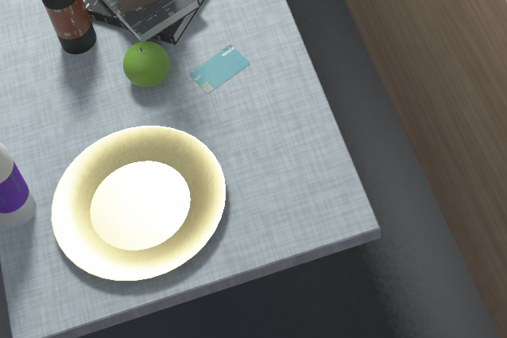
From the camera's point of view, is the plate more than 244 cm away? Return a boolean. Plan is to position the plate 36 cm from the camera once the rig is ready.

false

